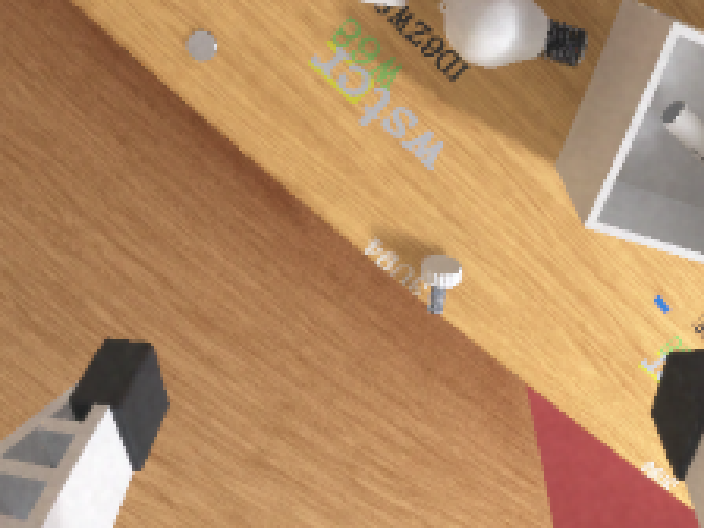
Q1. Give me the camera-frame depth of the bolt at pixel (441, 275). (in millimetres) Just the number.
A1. 451

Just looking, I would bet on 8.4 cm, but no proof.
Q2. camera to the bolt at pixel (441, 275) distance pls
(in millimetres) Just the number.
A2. 451

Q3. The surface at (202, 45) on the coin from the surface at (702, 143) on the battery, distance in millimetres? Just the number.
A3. 341

